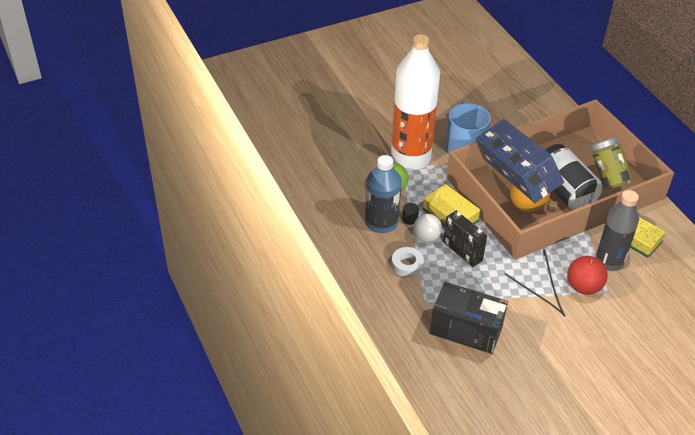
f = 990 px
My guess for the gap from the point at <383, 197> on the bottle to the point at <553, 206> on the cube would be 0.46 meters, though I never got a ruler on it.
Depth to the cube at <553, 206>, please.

2.04 meters

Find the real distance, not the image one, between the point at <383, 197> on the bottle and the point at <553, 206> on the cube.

0.37 meters

